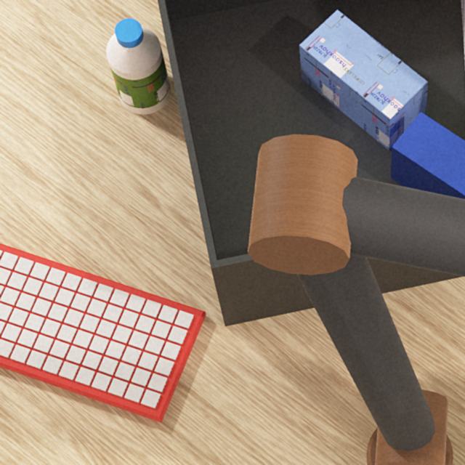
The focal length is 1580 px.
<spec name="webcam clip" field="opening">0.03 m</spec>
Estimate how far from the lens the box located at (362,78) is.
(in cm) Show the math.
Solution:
Real size ≈ 15.1 cm
Endpoints: (310, 35), (413, 120)
Size in pixels = √((413 - 310)² + (120 - 35)²) = 134 px
Distance from the camera = focal length · real size / size in pixels = 1580 · 15.1 / 134 = 178.0 cm
